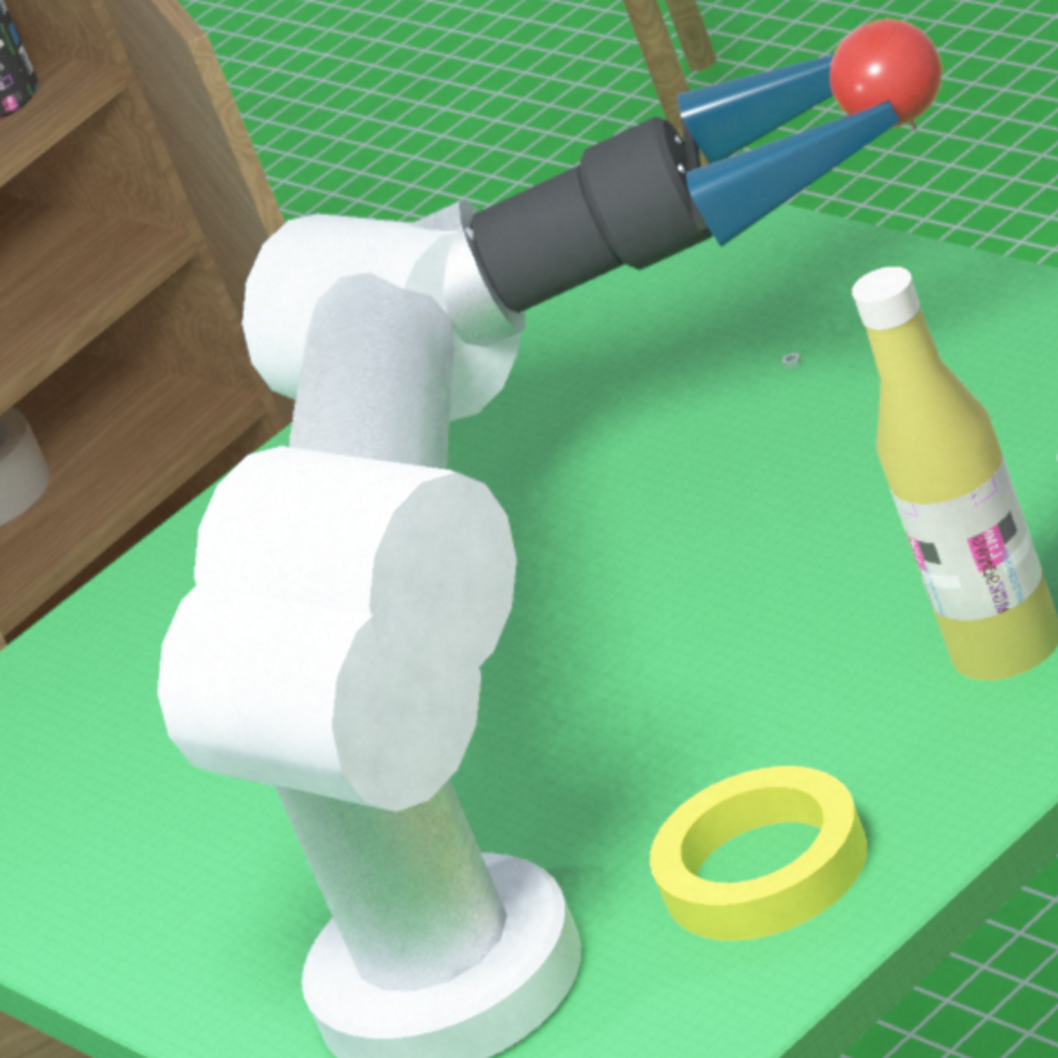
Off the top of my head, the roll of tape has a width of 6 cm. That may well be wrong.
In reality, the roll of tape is 11 cm wide.
